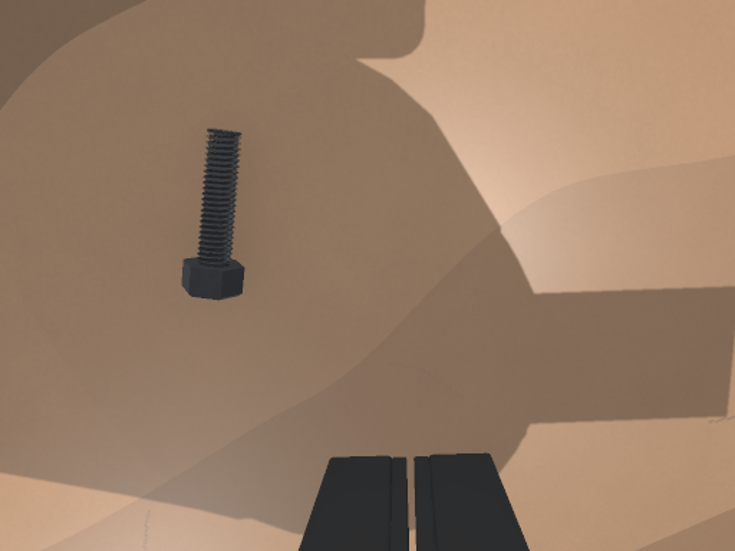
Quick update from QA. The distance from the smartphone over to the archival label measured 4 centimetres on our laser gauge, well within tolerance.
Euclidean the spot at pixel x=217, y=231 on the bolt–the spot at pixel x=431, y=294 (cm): 4
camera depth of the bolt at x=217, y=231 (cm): 11
